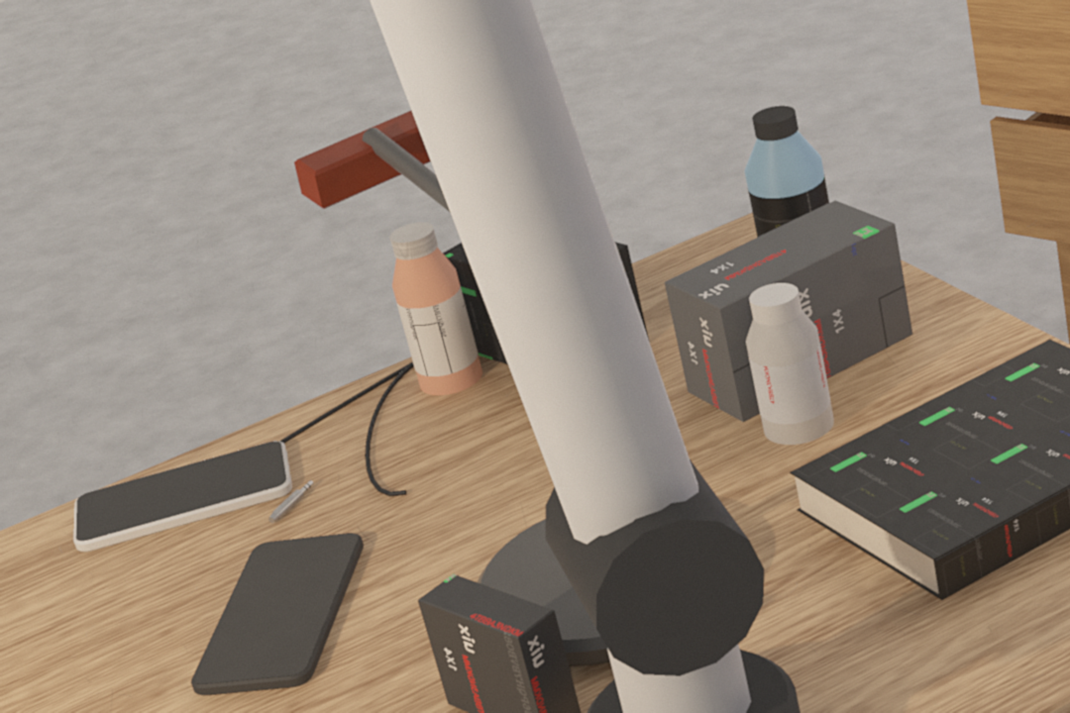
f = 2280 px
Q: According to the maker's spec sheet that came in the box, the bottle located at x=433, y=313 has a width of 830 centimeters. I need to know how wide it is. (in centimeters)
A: That 830 centimeters doesn't fit this picture. I'd estimate 4.3 centimeters.
